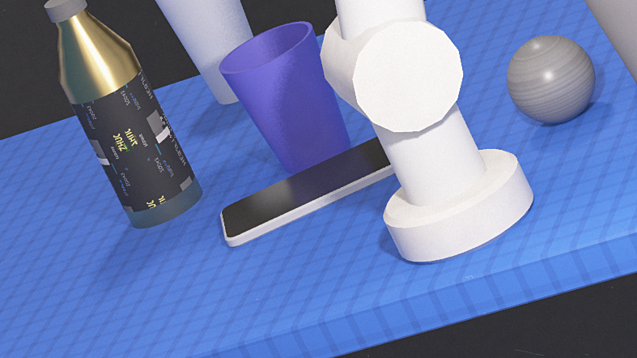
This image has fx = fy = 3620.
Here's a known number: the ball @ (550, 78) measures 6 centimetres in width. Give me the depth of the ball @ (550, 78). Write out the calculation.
Real size = 6.0 cm (as stated)
Endpoints: (507, 79), (595, 79)
Size in pixels = 595 - 507 = 88 px
Distance = focal length × real size / size in pixels = 3620 × 6.0 / 88 = 246.8 cm
